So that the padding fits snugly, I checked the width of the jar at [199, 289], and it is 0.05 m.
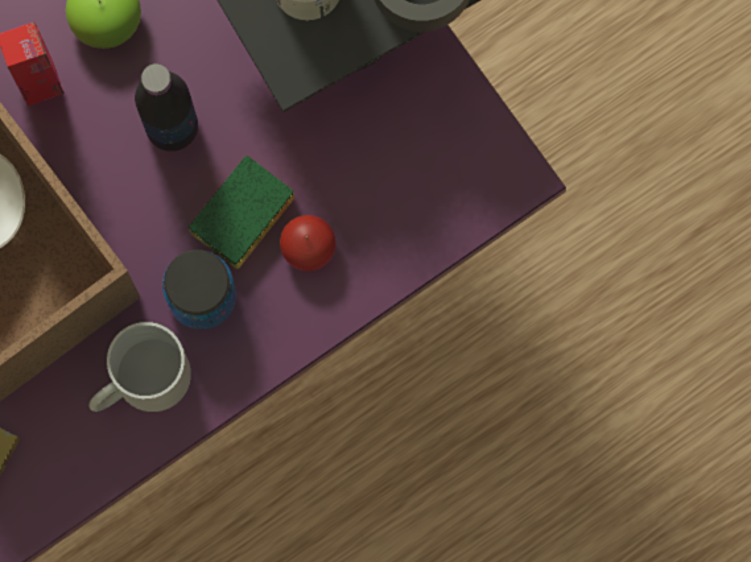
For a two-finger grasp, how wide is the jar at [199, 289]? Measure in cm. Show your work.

Actual span = 5.0 cm (from the question)
Answer: 5.0 cm
